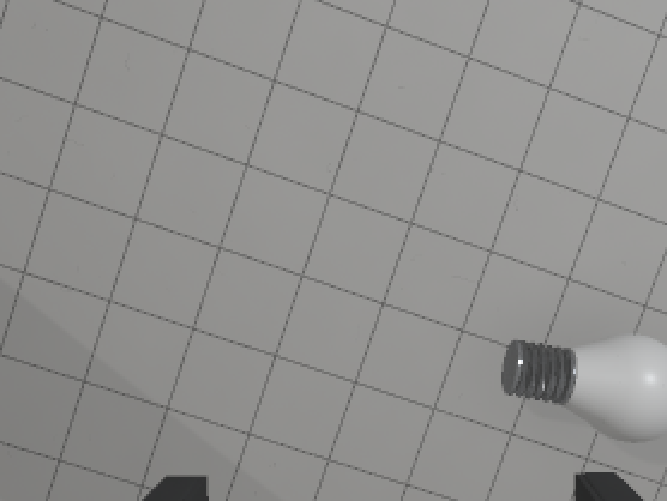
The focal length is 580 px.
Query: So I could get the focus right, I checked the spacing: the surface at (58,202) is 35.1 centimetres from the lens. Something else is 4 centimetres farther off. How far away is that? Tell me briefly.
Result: That would be 39.1 centimetres.
